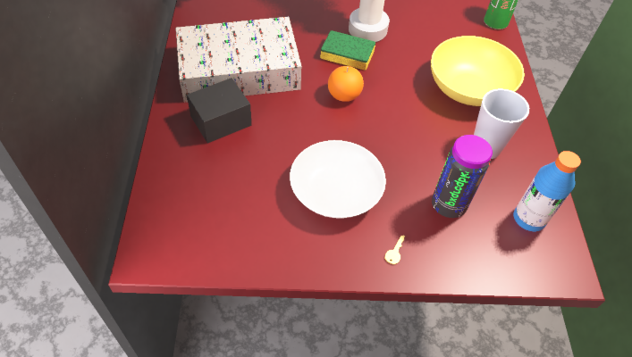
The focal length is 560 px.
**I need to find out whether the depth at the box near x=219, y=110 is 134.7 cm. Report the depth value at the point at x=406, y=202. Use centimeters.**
94.9 cm

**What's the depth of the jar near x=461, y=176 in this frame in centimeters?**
83.9 cm

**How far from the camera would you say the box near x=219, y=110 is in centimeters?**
97.3 cm

